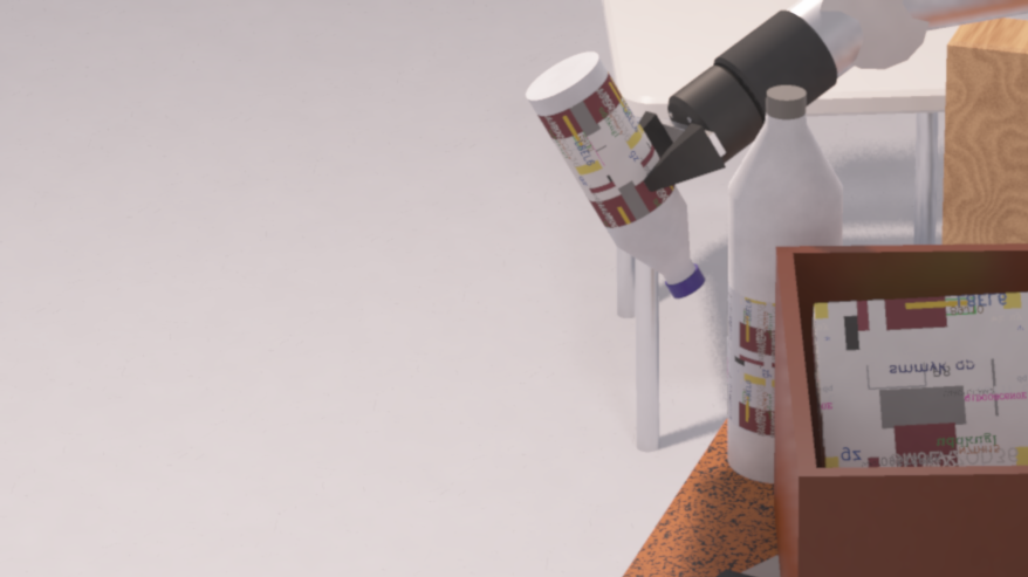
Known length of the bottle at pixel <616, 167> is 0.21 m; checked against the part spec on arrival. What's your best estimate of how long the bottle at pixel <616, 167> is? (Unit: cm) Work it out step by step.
Real size = 21.0 cm (your figure)
Answer: 21.0 cm
